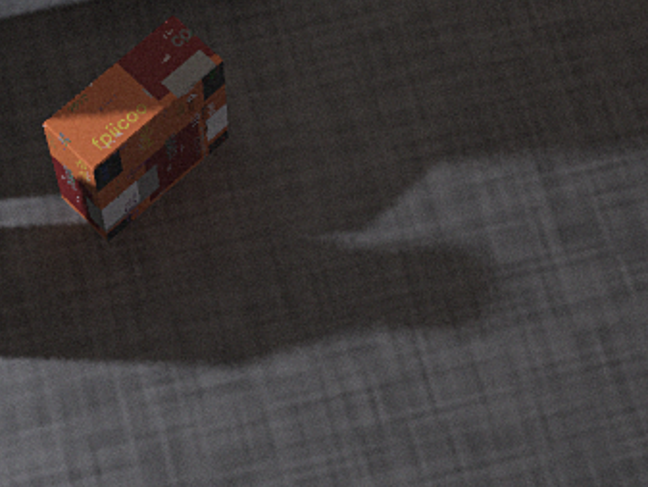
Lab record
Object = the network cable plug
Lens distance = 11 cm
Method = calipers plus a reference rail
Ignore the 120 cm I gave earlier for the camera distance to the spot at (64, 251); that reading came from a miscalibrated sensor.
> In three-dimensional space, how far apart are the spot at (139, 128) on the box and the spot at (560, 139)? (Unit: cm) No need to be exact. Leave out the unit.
21
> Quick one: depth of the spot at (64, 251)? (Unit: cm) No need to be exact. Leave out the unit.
88
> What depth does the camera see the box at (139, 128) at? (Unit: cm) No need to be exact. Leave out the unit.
82
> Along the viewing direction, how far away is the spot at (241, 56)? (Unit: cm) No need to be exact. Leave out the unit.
92
